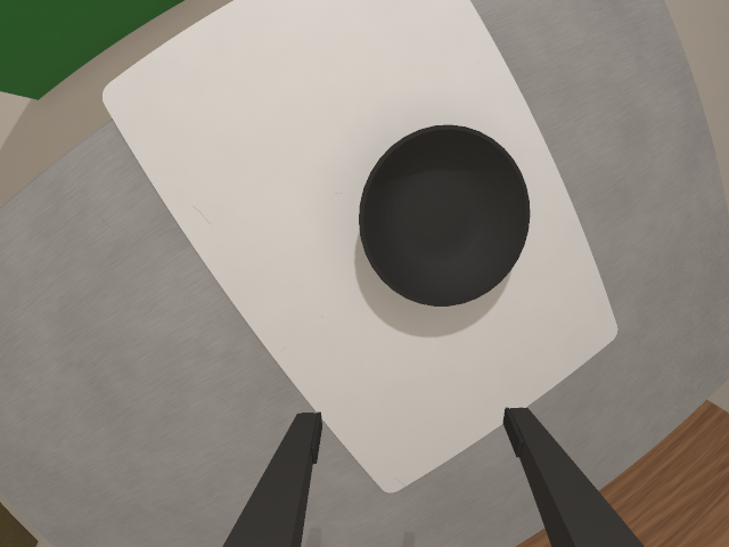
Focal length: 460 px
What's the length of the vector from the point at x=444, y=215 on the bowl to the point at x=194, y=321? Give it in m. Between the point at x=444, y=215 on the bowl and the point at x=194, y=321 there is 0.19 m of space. 0.19
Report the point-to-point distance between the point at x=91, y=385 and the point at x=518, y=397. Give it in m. 0.347
